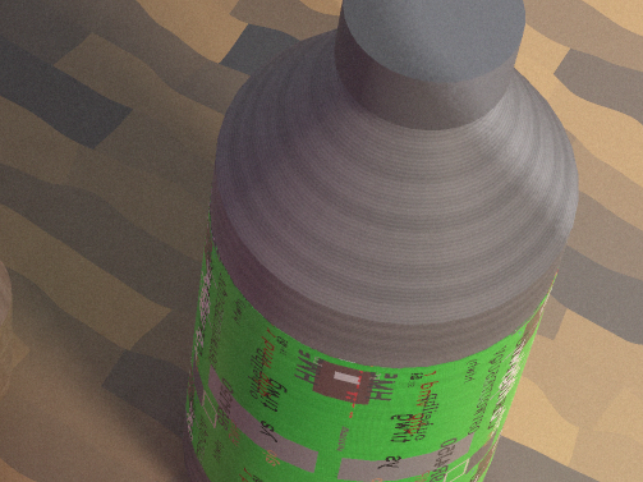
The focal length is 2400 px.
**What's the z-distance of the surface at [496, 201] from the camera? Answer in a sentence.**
It's 409 millimetres away.

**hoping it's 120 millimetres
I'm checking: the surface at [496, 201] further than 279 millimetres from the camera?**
Yes.

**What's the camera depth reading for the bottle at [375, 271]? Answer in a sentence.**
That's 409 millimetres.

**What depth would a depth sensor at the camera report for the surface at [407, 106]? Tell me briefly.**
Looks like 391 millimetres.

